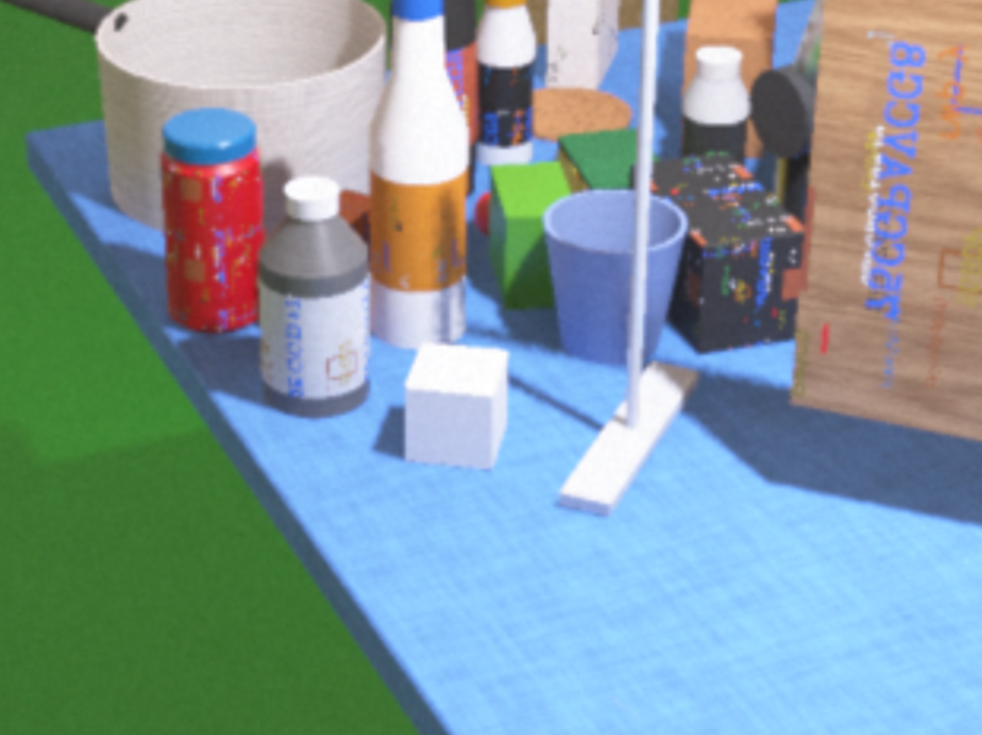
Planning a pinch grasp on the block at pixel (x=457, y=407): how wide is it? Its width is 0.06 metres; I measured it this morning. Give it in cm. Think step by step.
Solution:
Physical size = 6.0 cm (given)
Answer: 6.0 cm
